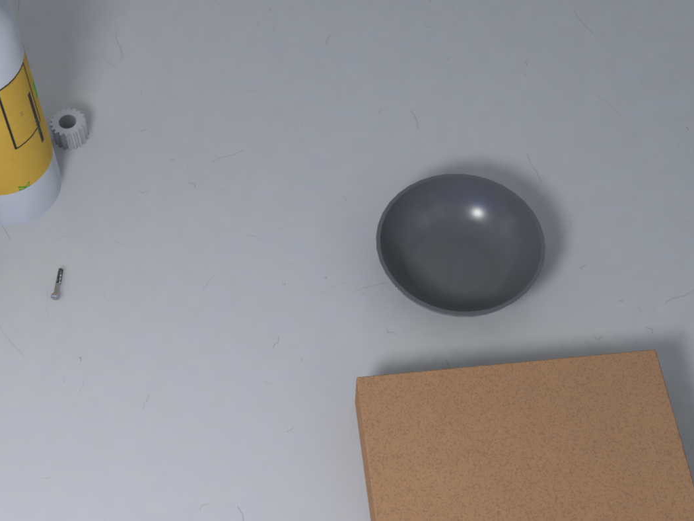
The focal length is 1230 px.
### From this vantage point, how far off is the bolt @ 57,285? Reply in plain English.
Measured from the camera, the bolt @ 57,285 is 0.916 metres away.

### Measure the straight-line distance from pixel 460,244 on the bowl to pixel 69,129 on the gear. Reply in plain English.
A straight line from pixel 460,244 on the bowl to pixel 69,129 on the gear would be 0.322 metres long.

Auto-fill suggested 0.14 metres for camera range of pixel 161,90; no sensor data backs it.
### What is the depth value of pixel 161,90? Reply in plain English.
The z-distance from the camera to pixel 161,90 is 1.025 metres.

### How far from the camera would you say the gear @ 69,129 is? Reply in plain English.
The gear @ 69,129 sits 0.976 metres from the camera.

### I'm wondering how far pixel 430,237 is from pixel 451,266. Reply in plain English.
A string stretched from pixel 451,266 to pixel 430,237 would measure 0.03 metres.

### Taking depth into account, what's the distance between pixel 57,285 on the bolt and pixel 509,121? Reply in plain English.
Straight-line distance, pixel 57,285 on the bolt to pixel 509,121: 0.386 metres.

